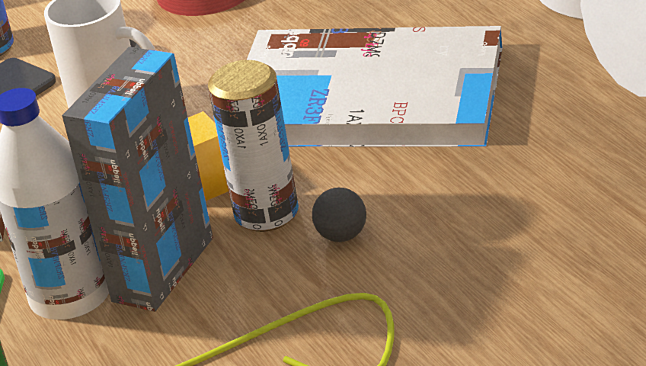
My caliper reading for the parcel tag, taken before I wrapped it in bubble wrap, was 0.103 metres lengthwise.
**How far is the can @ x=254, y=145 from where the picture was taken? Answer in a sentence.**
It's roughly 1.257 metres from the lens.

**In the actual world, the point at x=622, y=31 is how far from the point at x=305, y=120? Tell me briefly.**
~0.31 metres

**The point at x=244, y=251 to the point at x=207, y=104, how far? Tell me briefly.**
roughly 0.223 metres

